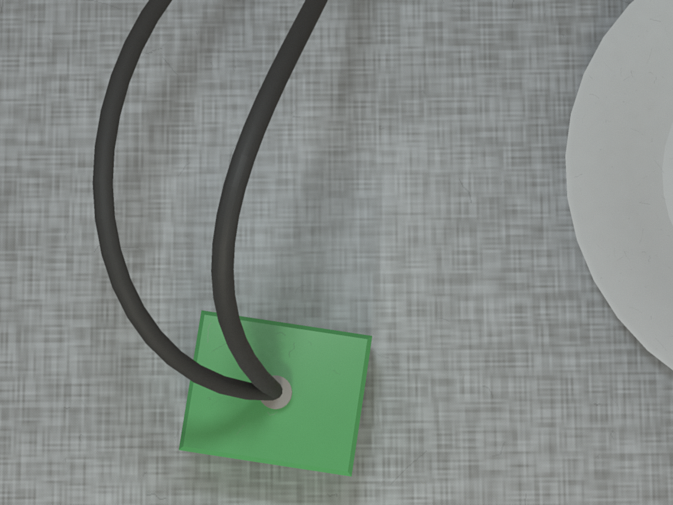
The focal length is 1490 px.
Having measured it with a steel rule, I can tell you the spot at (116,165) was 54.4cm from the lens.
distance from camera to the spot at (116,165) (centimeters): 54.4
